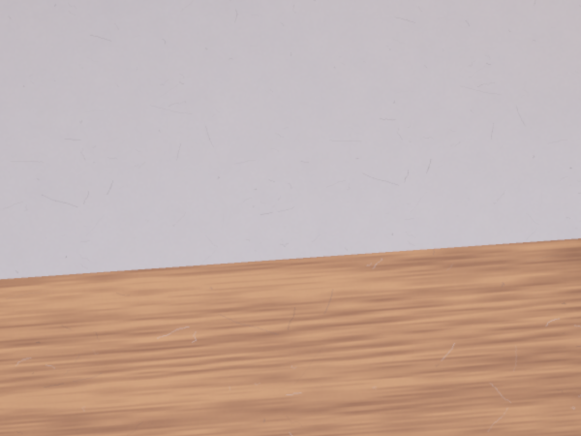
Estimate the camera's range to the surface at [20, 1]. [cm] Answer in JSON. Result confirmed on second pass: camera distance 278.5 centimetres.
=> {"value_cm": 278.5}
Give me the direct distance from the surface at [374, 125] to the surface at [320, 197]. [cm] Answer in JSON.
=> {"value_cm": 12.9}
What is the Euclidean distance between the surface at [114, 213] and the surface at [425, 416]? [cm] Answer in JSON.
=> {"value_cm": 137.8}
